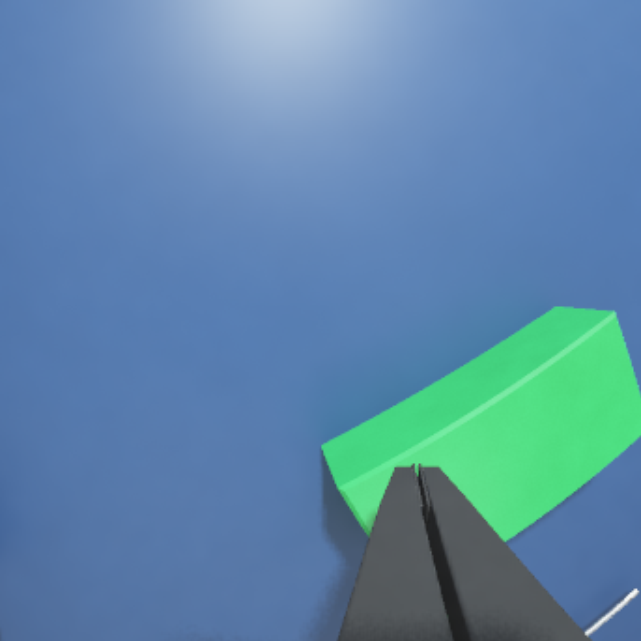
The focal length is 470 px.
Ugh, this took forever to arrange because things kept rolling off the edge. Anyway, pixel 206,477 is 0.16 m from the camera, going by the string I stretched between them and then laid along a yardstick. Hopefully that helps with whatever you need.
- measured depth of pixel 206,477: 0.16 m
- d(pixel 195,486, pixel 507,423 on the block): 0.108 m
